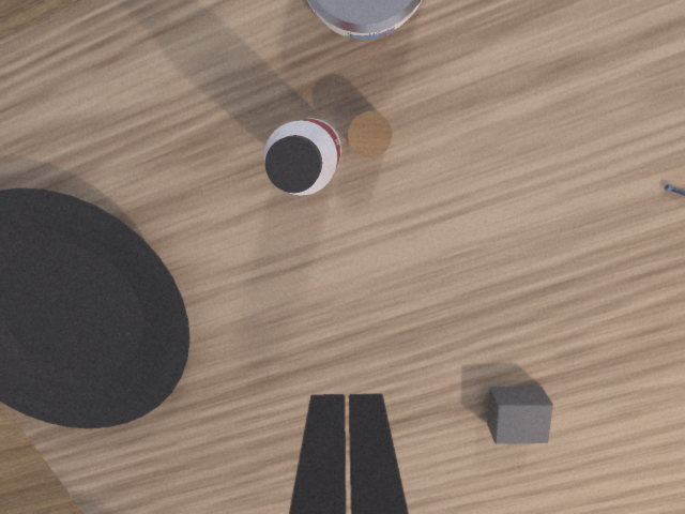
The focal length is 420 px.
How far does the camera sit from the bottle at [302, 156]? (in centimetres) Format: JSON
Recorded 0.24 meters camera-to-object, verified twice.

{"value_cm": 24}

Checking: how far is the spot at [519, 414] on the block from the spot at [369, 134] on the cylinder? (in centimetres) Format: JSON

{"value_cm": 27.8}

